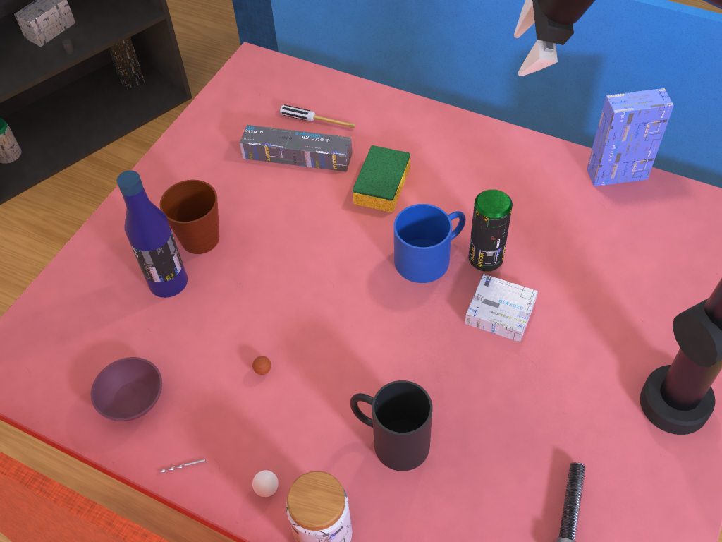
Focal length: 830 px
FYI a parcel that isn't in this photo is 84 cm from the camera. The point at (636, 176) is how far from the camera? Relative to the camera, the point at (636, 176) sits at a depth of 134 cm.
